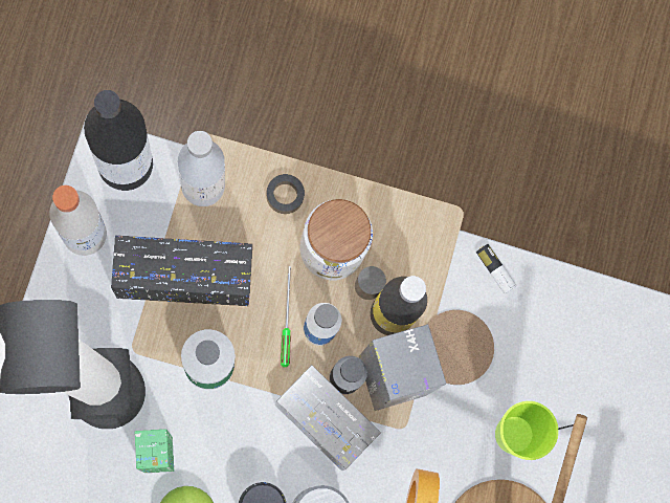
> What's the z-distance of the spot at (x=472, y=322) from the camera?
1.95 meters
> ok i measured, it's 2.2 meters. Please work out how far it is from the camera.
2.2 meters
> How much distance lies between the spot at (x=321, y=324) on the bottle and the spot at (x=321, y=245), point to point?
0.11 meters
